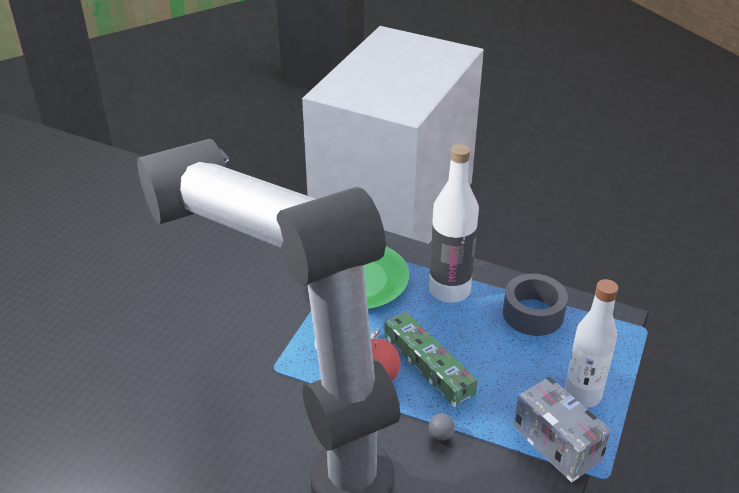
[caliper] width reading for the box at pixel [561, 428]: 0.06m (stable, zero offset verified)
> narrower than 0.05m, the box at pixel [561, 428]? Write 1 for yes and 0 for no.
0
